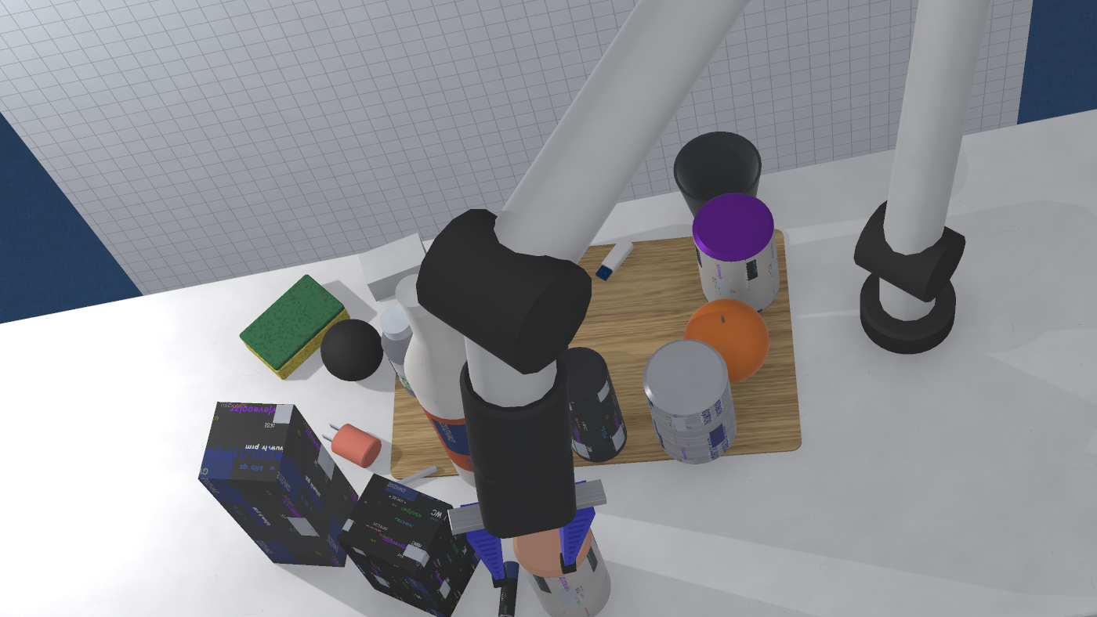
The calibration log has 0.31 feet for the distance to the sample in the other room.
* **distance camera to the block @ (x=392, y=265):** 5.1 feet
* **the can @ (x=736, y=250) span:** 0.3 feet
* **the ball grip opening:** 0.2 feet
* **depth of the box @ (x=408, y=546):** 4.3 feet
